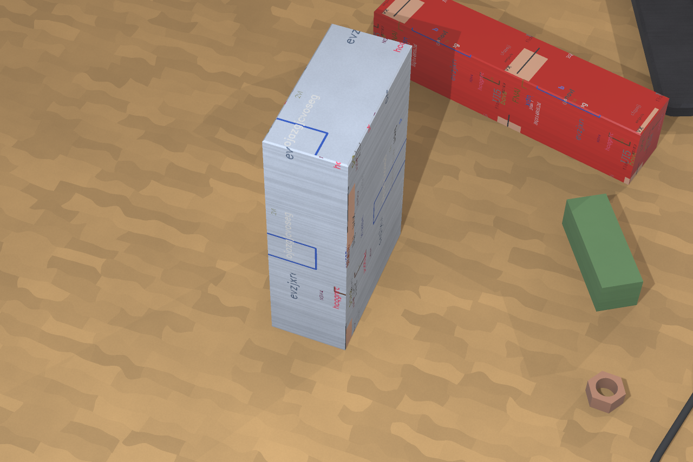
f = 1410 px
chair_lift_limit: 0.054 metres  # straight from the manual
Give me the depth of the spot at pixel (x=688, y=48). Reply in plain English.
Maybe 0.964 metres.
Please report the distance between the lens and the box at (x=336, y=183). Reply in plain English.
Somewhere near 0.706 metres.
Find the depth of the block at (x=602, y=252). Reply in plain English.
I'd say 0.835 metres.
